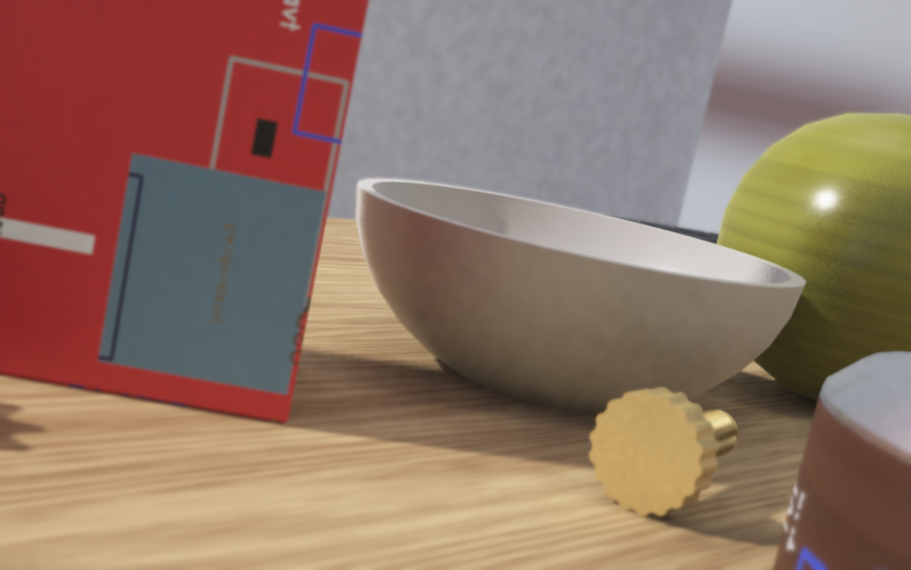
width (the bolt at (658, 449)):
0.019 meters
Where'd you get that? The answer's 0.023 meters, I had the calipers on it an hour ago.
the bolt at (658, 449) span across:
0.023 meters
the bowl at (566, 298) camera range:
0.256 meters
